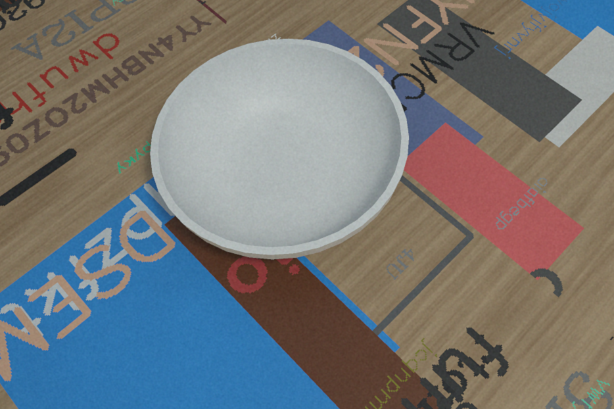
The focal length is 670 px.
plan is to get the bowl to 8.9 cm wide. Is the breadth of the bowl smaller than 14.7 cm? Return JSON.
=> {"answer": true}
